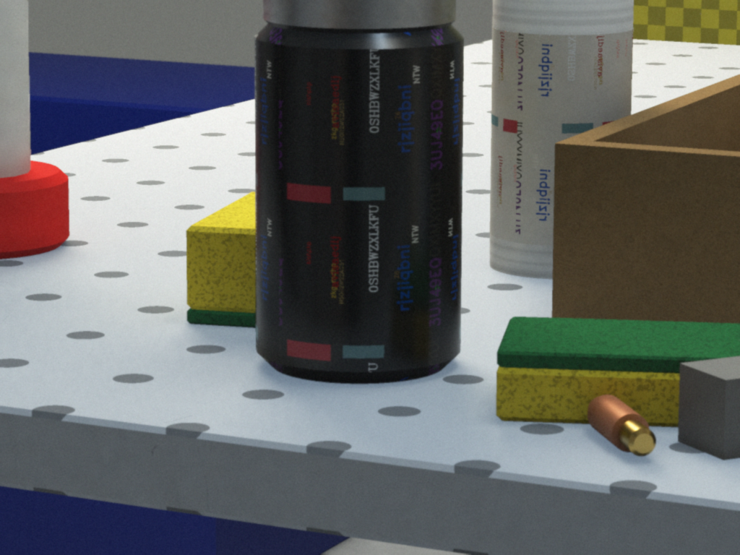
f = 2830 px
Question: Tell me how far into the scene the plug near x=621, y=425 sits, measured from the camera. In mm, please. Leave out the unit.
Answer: 954

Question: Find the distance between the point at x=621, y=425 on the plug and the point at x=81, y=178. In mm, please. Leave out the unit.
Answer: 612

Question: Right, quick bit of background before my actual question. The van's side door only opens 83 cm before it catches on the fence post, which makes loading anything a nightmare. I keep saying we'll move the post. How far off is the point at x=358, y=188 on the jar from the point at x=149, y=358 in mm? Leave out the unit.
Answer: 119

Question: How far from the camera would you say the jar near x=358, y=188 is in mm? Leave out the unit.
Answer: 1032

